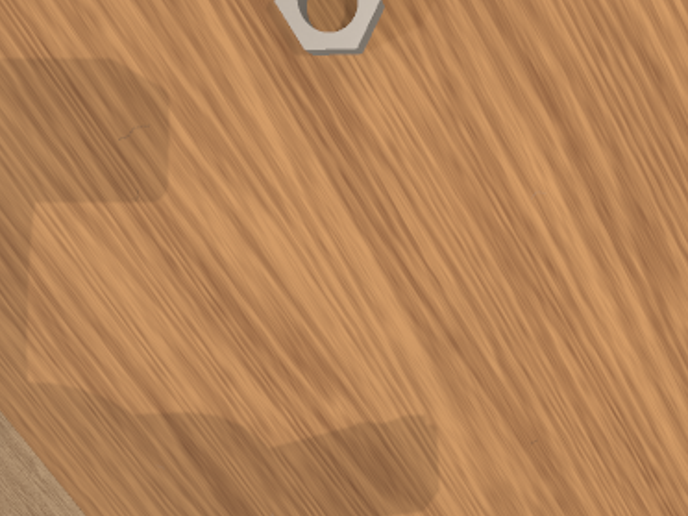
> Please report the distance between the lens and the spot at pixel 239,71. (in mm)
Around 217 mm.
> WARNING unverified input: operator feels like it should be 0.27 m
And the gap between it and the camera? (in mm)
217 mm from the camera.
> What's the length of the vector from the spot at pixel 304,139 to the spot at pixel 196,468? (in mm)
Approximately 122 mm.
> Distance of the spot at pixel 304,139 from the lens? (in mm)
Its depth is about 217 mm.
